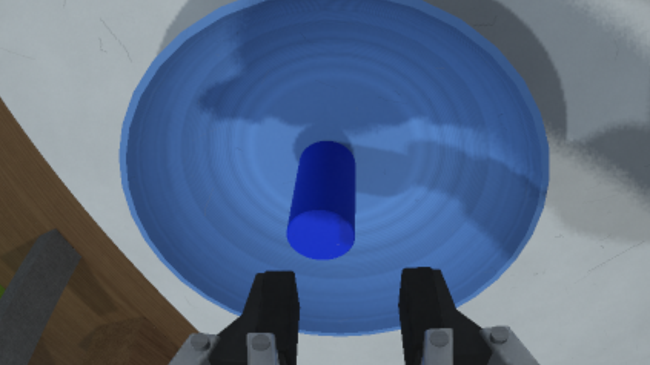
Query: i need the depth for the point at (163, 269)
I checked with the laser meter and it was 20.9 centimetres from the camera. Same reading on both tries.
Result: 20.9 centimetres
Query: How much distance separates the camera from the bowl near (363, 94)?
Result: 14.5 centimetres
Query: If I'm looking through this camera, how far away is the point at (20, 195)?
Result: 99.4 centimetres
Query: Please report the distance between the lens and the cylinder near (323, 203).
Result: 12.8 centimetres
